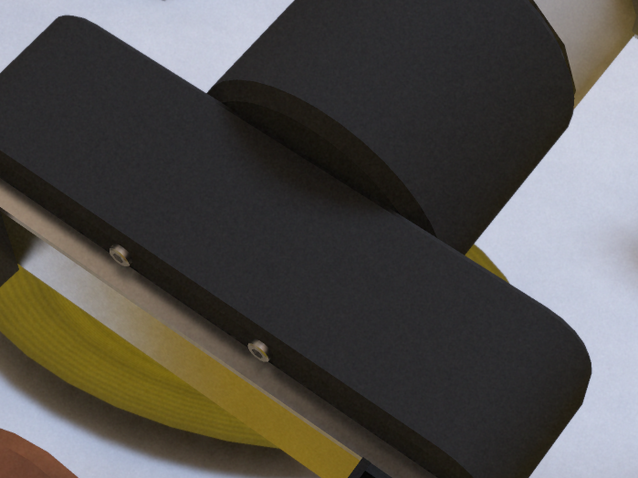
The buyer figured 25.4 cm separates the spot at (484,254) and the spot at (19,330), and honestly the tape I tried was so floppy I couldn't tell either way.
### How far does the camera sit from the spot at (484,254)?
It's 72.8 cm away.

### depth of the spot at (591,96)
95.5 cm from the camera.

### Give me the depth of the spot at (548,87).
Somewhere near 34.2 cm.

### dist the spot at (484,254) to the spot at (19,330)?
My estimate is 22 cm.

